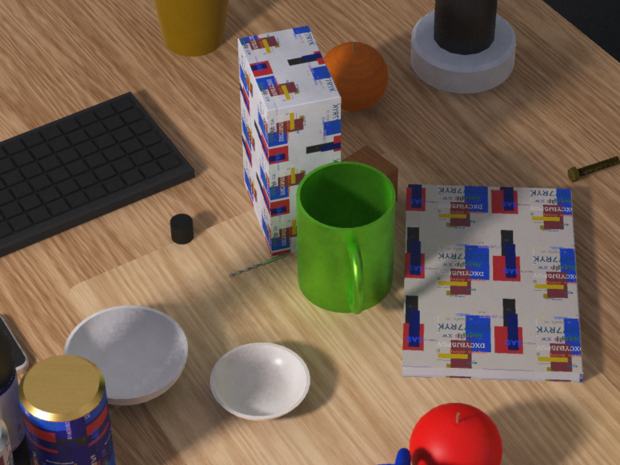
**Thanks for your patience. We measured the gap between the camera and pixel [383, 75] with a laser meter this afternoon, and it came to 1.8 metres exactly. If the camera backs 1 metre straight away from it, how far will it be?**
2.8 metres

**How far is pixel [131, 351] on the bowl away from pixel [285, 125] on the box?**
0.23 metres

